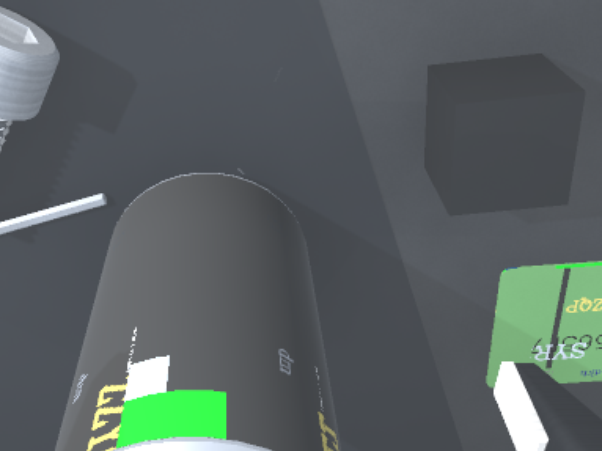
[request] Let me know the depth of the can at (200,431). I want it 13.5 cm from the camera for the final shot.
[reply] roughly 13.4 cm
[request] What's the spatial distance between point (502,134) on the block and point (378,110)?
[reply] roughly 4.2 cm
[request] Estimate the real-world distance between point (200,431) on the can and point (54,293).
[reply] roughly 13.7 cm
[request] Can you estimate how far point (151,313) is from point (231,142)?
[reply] roughly 7.9 cm
